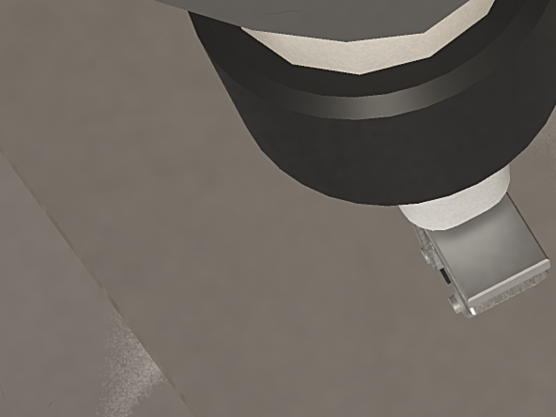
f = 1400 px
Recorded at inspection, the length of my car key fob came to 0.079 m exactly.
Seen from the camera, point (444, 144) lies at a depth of 0.268 m.
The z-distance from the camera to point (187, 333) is 1.409 m.
